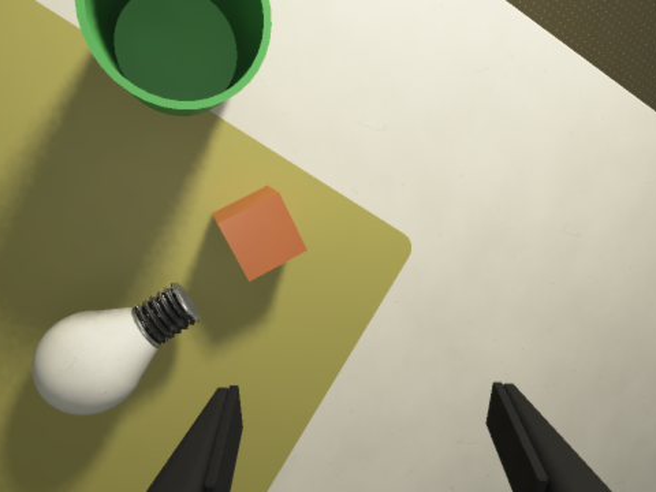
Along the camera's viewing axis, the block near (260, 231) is 25.8 centimeters out.
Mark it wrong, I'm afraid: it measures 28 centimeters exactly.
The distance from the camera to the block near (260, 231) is 28 centimeters.
